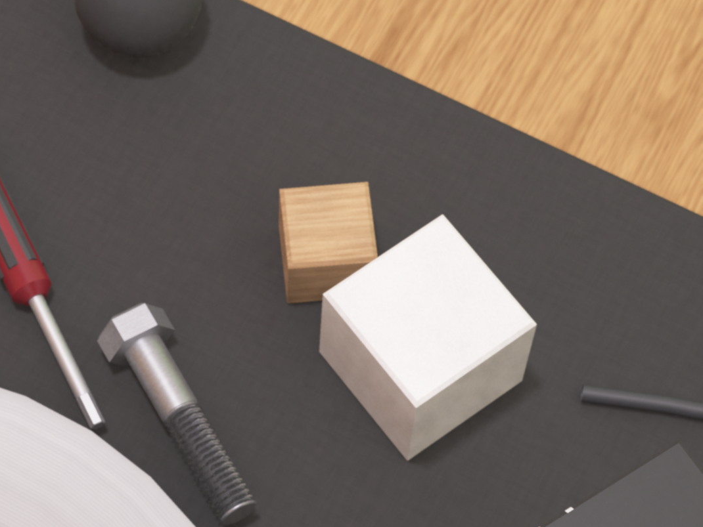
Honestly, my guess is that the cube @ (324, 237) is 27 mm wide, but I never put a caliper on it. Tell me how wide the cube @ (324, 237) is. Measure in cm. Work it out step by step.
Distance ≈ 69.4 cm
Edge pixels: (281, 246), (374, 236)
Size in pixels = sqrt((374 - 281)^2 + (246 - 236)^2) = 94 px
Focal length ≈ 2380 px
Real size = distance * size in pixels / focal length = 69.4 * 94 / 2380 = 2.7 cm
